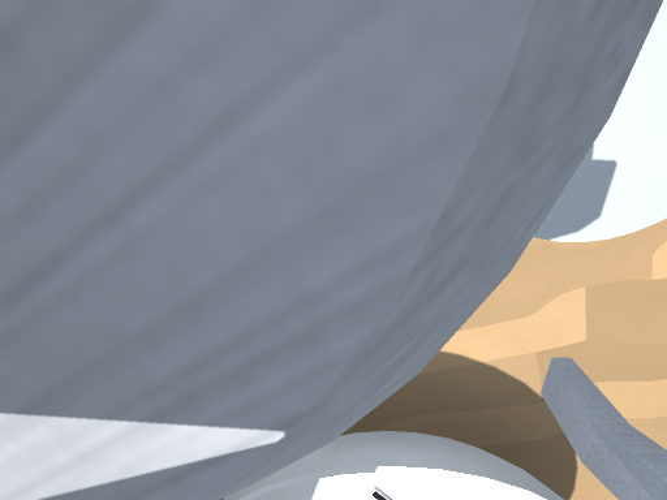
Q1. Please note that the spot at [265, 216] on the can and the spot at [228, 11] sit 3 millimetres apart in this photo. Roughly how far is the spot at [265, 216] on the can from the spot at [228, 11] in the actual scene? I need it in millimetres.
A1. 3 millimetres.

